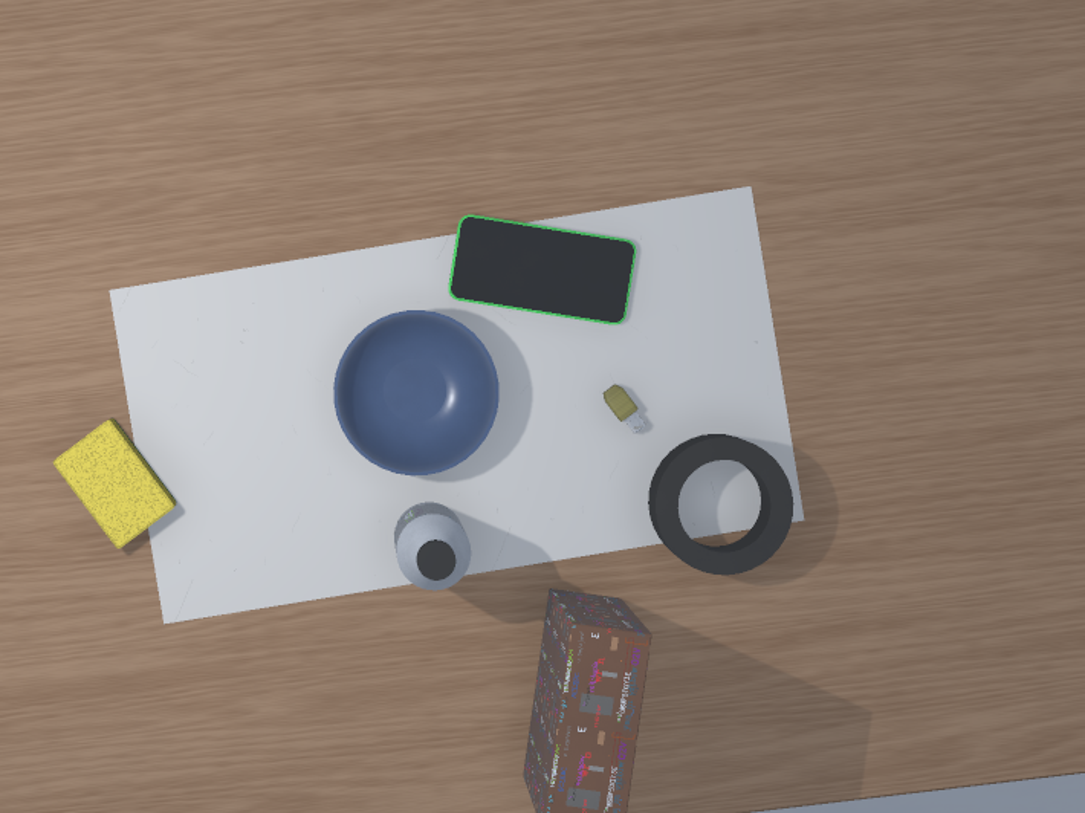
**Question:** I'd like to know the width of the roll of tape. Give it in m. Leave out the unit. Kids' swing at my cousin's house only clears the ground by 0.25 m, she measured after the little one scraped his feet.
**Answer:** 0.12

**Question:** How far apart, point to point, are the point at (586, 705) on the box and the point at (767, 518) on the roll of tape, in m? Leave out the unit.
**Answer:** 0.27

